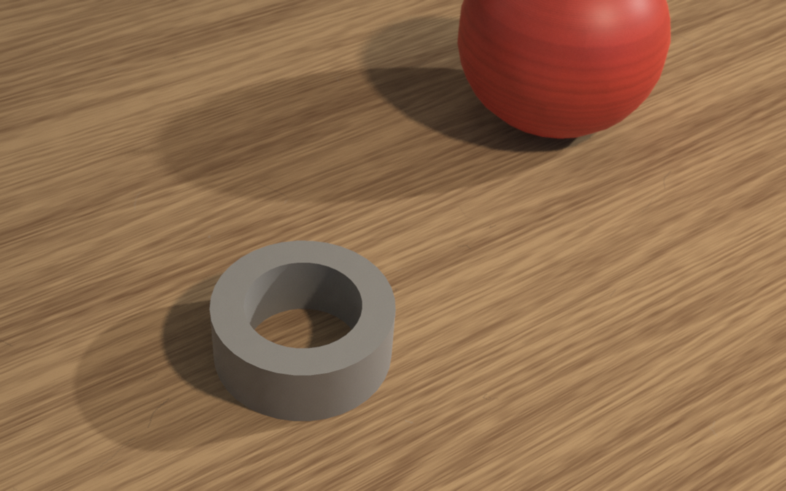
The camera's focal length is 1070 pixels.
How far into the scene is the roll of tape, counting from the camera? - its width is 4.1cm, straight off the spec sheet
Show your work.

Real span ≈ 4.1 cm (from the question)
Endpoints: (211, 330), (393, 330)
Span in pixels = 393 - 211 = 182 px
Distance from the camera = focal length × real span / span in pixels = 1070 × 4.1 / 182 = 24.1 cm
